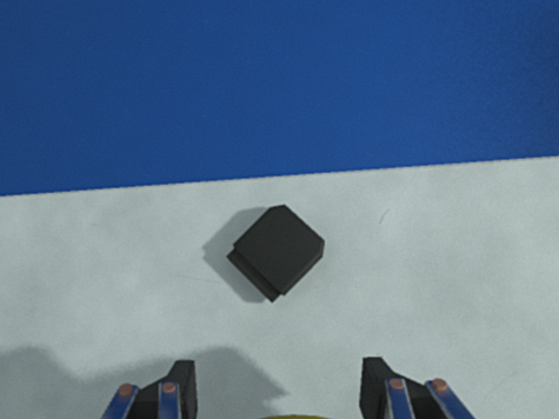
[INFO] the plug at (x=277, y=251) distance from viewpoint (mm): 207
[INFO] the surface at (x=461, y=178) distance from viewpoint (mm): 218
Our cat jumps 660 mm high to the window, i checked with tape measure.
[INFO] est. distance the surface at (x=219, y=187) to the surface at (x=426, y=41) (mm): 881
